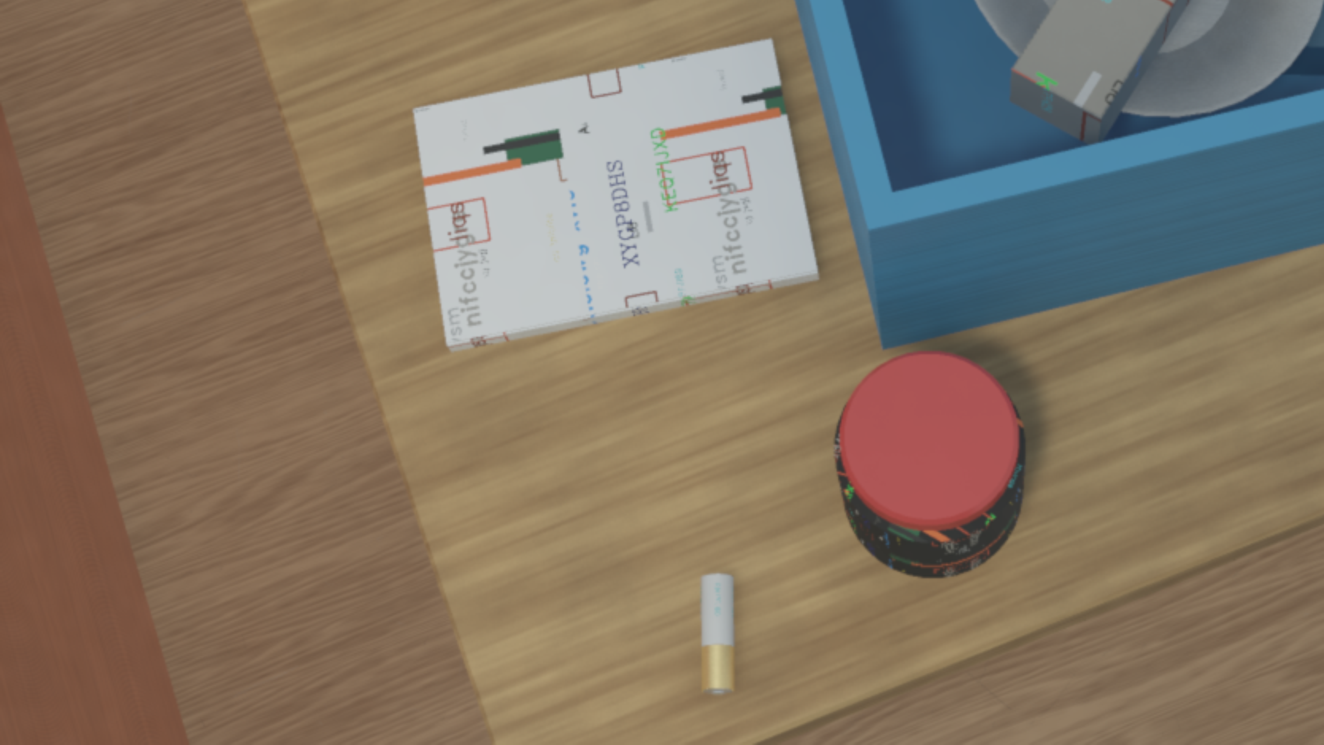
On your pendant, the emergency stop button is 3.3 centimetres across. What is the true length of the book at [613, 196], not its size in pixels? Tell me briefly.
around 17.2 centimetres

